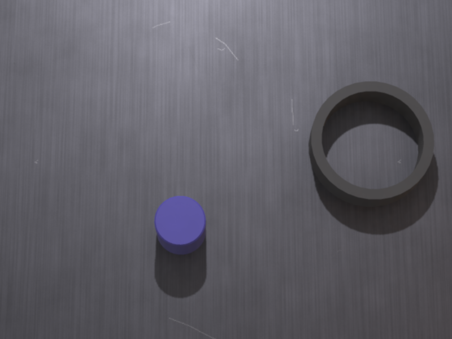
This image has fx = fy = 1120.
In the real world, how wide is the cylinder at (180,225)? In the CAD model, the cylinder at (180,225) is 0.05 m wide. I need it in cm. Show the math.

True size = 5.0 cm (from the question)
Answer: 5.0 cm
